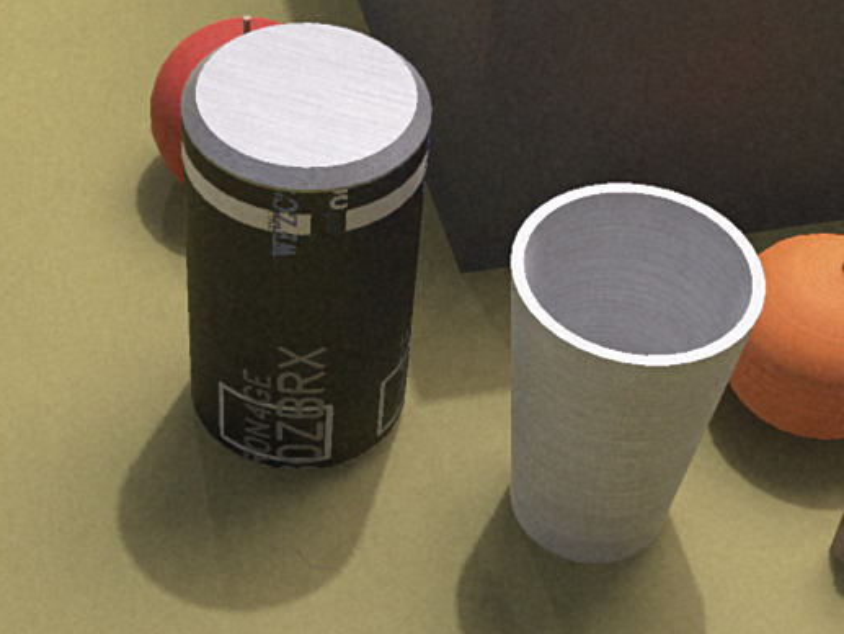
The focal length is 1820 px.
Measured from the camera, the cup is 46.3 cm away.
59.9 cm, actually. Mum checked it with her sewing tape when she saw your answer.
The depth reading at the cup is 59.9 cm.
